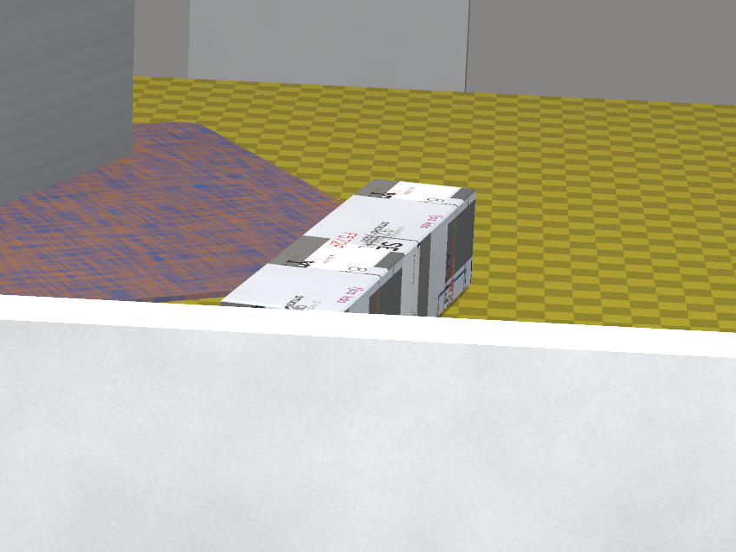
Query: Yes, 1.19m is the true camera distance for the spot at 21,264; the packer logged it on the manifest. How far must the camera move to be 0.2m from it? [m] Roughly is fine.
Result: 0.99
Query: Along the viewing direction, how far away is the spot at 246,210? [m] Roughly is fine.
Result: 1.29
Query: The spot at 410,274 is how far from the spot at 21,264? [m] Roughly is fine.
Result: 0.18
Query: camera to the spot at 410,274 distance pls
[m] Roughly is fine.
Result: 1.09
